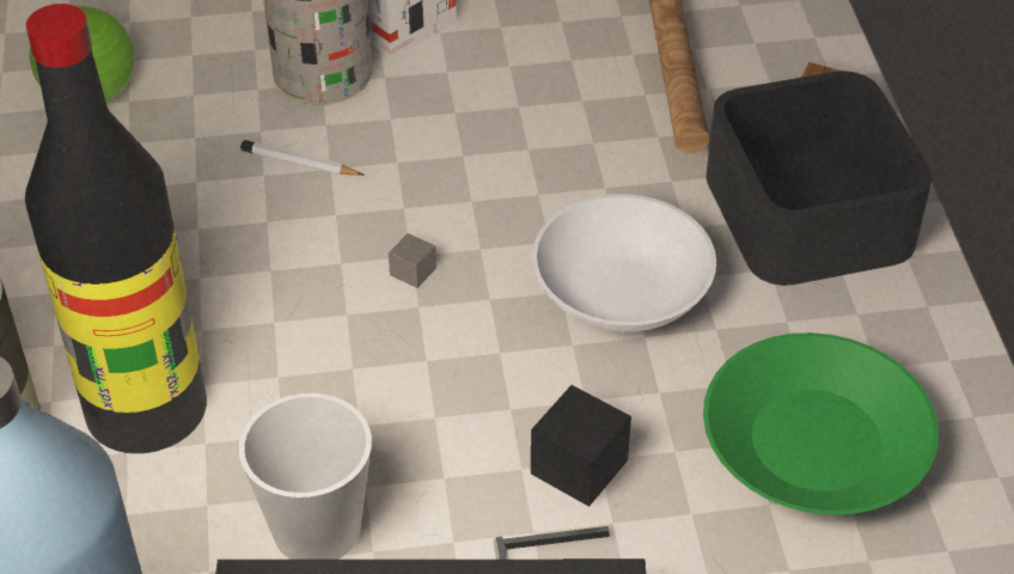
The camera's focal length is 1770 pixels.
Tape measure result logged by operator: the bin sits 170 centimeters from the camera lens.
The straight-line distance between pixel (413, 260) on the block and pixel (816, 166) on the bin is 41 centimeters.
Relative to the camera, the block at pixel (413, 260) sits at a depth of 157.7 centimeters.
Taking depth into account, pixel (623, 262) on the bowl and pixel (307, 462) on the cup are 37 centimeters apart.
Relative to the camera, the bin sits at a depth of 170 centimeters.
